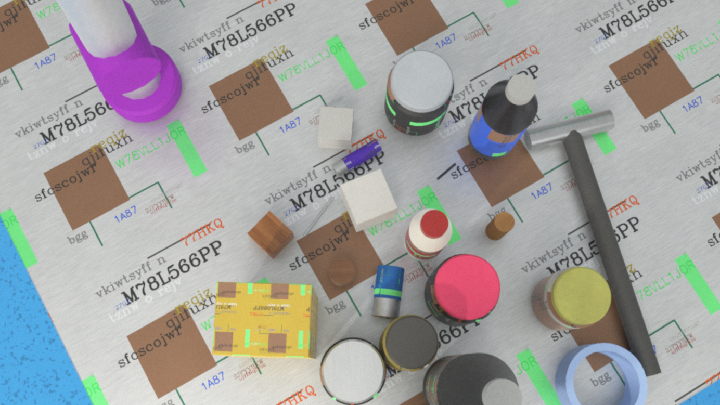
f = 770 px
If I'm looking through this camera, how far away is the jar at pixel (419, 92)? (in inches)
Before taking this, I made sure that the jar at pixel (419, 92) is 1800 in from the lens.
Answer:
It looks closer to 35 in, so I'd double-check that 1800 in.
